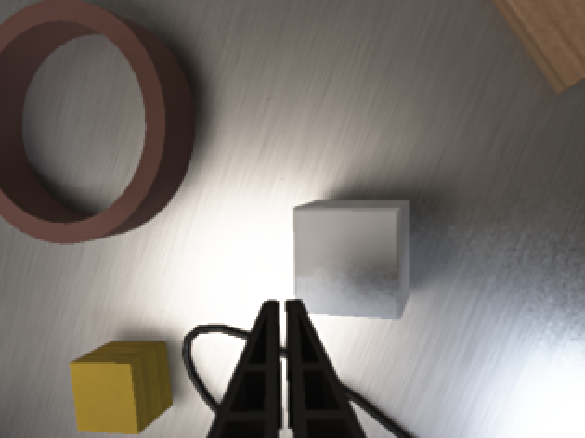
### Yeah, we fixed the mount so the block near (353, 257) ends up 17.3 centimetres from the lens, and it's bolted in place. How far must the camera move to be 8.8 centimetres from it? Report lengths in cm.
8.5 centimetres

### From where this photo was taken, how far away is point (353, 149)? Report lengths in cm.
about 20.5 centimetres

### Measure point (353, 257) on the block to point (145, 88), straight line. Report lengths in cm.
about 9.5 centimetres

